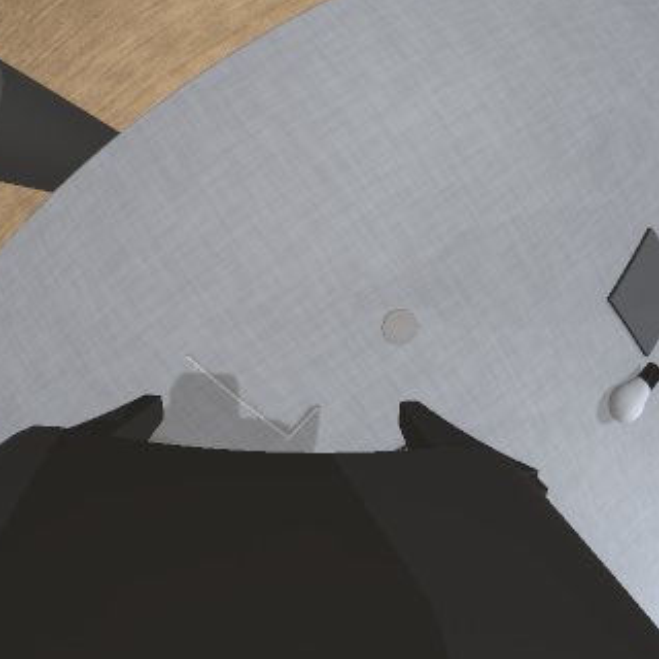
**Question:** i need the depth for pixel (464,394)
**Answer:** 0.227 m

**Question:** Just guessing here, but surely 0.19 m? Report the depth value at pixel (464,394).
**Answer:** 0.227 m

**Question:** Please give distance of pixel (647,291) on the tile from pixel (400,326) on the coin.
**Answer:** 0.191 m

